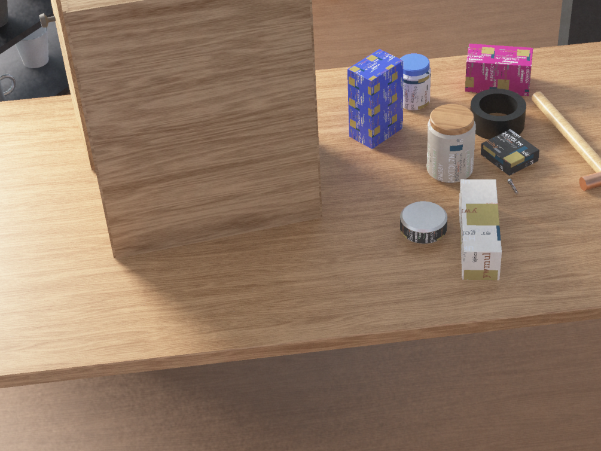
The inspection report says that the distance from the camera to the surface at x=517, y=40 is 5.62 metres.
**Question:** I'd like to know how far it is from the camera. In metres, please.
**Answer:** 5.62 metres

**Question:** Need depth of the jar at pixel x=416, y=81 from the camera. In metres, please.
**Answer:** About 3.27 metres

